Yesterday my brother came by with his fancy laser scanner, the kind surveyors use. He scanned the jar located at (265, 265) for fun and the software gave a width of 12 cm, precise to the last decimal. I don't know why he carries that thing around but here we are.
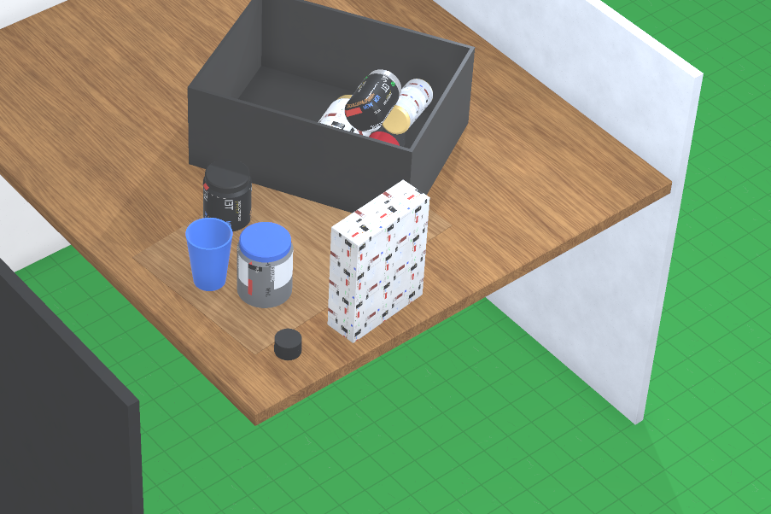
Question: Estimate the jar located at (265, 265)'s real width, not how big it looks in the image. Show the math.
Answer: Physical size ≈ 12.0 cm (as stated)
No estimate is needed, so the answer is 12.0 cm.
